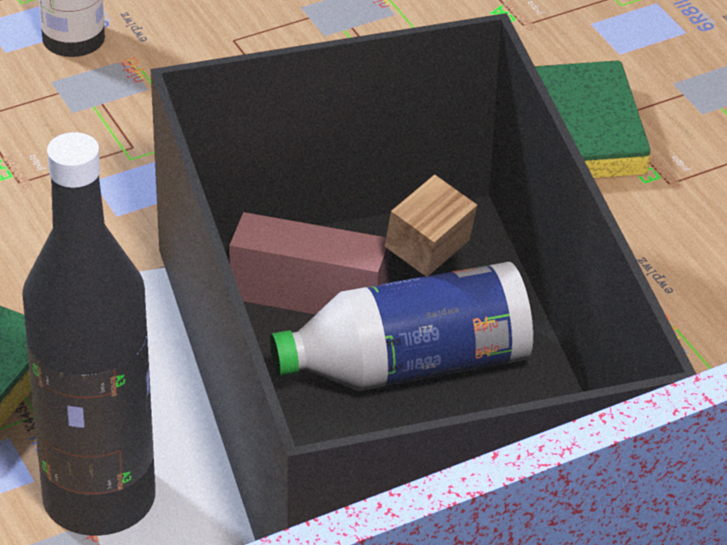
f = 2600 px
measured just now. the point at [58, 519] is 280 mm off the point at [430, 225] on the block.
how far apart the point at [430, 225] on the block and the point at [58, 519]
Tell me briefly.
280 mm, as you mentioned.
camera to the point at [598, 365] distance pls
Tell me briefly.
1539 mm from the camera.
